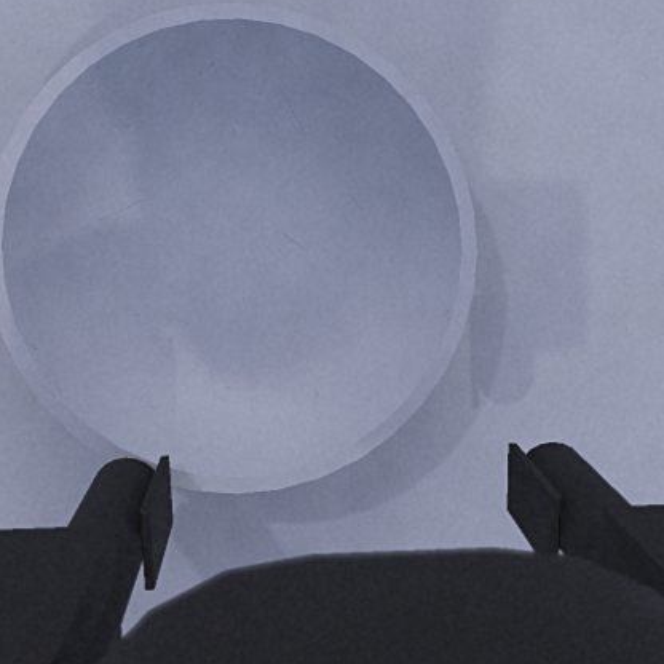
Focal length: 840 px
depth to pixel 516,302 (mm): 187
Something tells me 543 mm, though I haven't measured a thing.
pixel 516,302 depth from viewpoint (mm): 187
